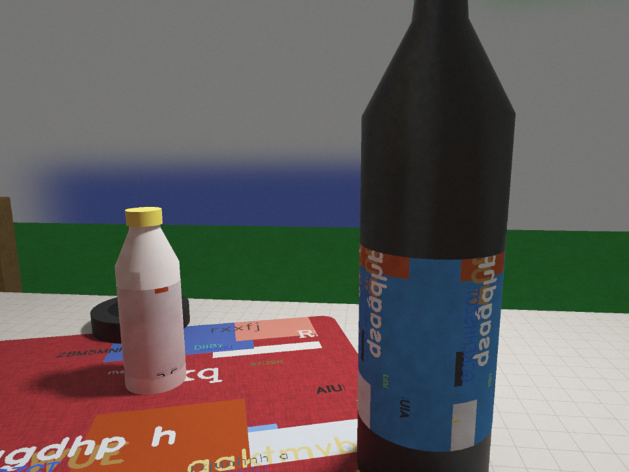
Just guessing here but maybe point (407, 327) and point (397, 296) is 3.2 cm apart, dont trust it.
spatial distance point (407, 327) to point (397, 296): 1.8 cm.
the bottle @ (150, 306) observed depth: 39.2 cm.
